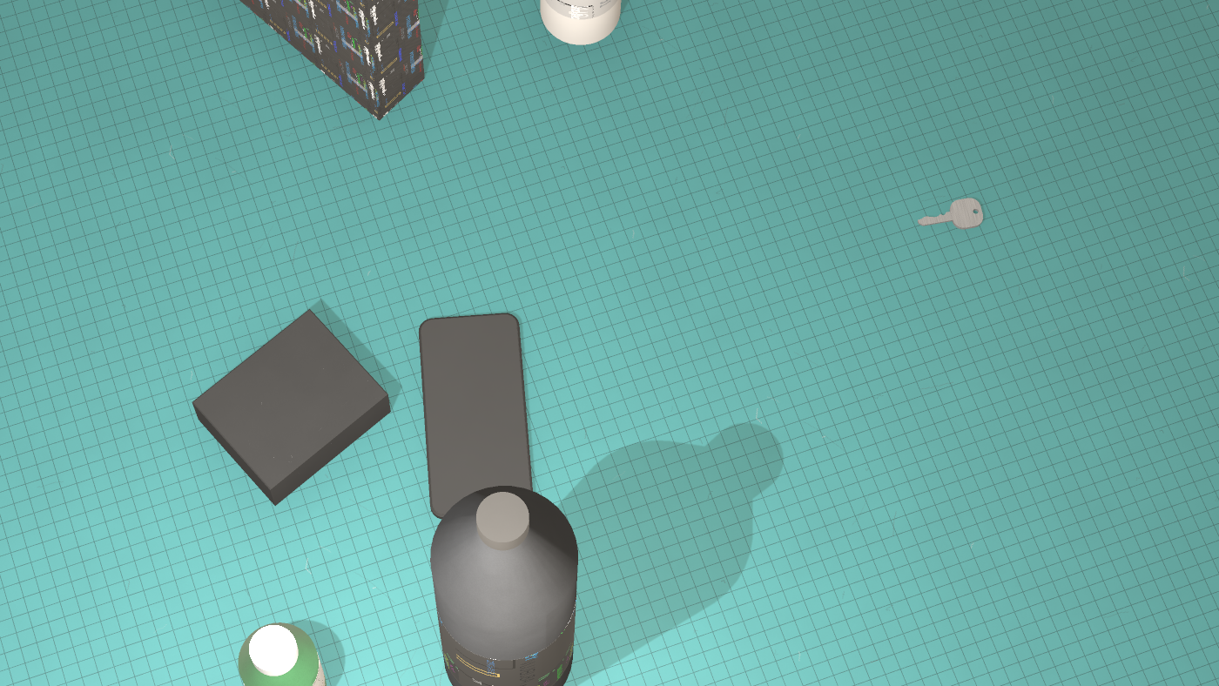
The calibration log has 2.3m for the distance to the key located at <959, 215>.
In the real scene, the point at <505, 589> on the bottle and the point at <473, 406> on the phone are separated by 0.4m, point to point.
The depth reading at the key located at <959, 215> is 2.3m.
